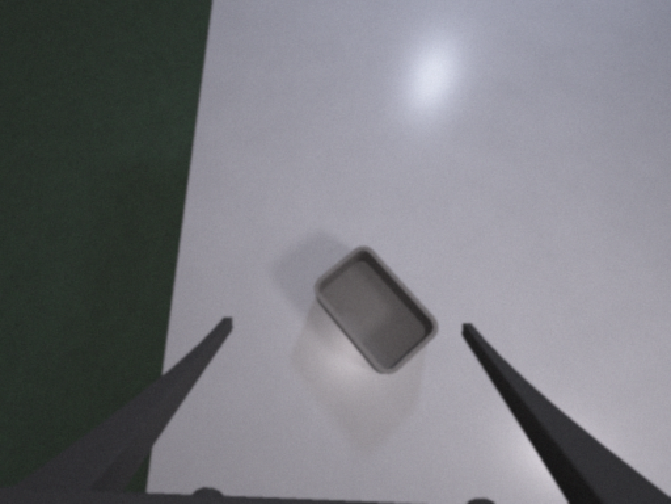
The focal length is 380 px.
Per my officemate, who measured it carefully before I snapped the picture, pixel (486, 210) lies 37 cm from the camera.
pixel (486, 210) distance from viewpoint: 37 cm
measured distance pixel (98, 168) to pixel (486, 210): 101.7 cm
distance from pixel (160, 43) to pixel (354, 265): 113.8 cm
